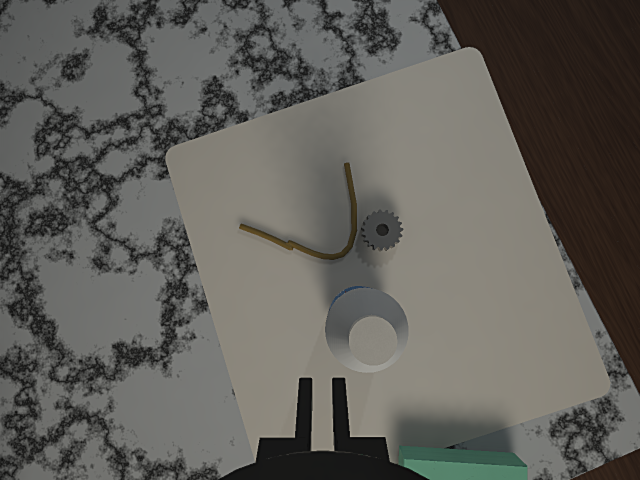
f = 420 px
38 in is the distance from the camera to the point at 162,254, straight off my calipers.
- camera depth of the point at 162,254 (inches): 38
